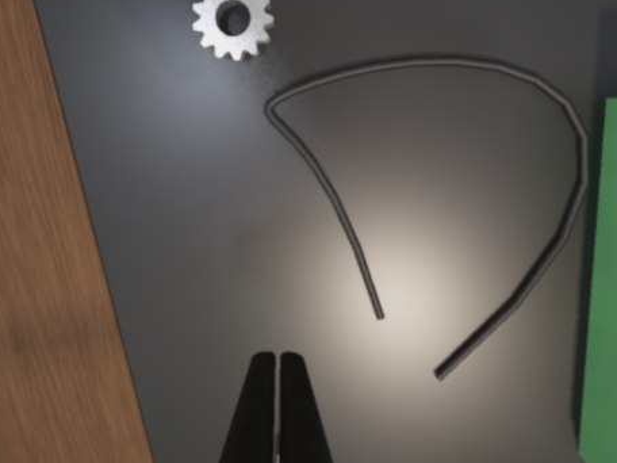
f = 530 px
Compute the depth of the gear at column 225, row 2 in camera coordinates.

Approximately 186 mm.

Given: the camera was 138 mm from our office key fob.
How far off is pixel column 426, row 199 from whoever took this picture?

Approximately 226 mm.

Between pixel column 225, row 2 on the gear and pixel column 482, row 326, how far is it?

Approximately 175 mm.

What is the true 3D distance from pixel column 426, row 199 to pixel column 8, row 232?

Approximately 1052 mm.

